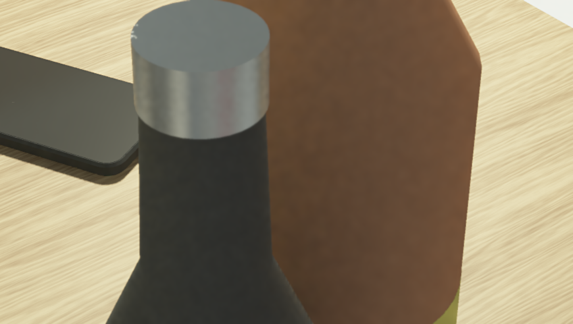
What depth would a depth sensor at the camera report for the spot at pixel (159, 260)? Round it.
35 cm.
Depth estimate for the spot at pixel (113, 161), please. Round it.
79 cm.
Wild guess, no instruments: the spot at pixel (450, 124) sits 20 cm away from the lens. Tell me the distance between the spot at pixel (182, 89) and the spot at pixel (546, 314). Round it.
42 cm.
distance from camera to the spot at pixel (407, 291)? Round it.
46 cm.
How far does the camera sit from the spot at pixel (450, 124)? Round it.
43 cm.
